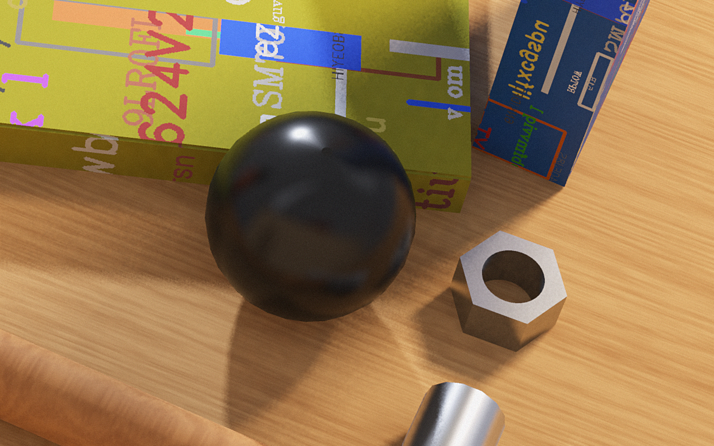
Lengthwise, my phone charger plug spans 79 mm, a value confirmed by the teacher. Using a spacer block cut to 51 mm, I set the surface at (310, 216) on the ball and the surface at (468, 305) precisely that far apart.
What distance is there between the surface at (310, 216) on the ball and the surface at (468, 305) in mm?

51 mm

